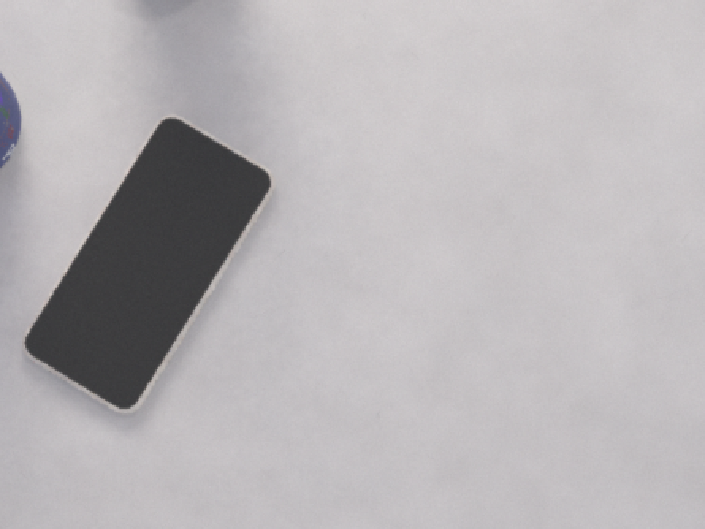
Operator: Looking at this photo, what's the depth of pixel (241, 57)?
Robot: 2.68 m
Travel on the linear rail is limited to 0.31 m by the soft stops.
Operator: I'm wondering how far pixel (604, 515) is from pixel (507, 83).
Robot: 0.25 m
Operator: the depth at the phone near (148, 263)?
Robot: 2.66 m
